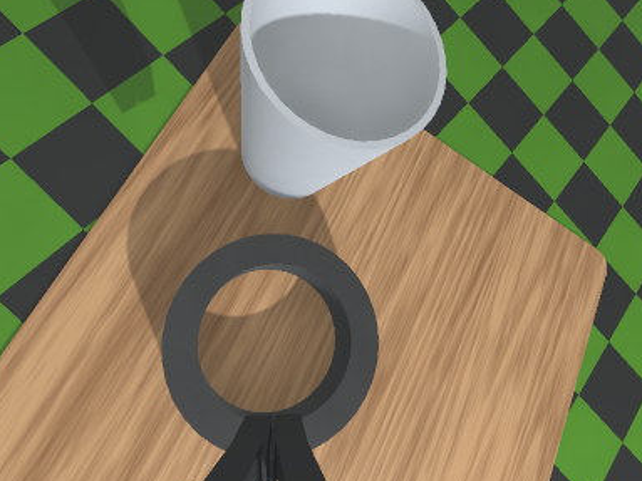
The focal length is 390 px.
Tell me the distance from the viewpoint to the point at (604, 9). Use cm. 35.5 cm.
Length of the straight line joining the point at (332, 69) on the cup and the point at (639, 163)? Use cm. 28.8 cm.
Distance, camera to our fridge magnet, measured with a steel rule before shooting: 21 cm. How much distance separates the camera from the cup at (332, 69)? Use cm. 19.9 cm.
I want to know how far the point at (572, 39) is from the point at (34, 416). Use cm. 44.7 cm.
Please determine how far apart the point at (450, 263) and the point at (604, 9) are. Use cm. 28.7 cm.
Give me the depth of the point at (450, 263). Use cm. 25.4 cm.
